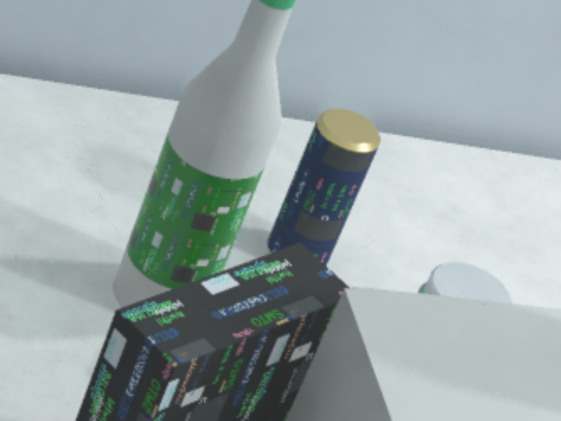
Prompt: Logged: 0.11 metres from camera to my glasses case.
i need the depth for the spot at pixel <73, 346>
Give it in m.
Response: 1.65 metres

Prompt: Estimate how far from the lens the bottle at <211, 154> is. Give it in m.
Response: 1.61 metres

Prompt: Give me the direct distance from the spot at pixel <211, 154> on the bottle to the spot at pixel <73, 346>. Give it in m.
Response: 0.18 metres

